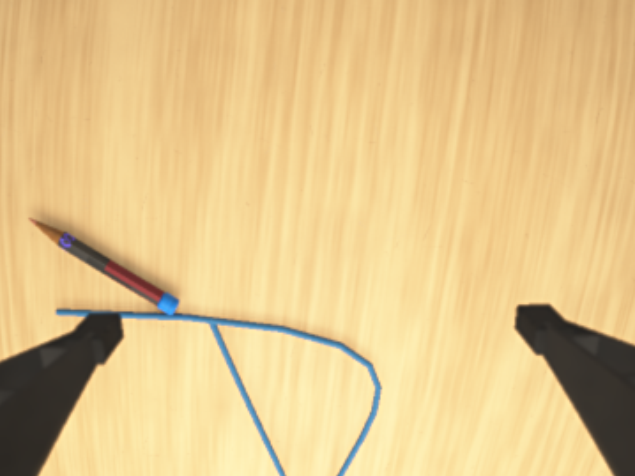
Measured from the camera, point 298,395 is 34 centimetres away.
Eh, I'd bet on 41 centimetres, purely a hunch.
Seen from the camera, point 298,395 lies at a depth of 34 centimetres.
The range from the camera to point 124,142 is 31 centimetres.
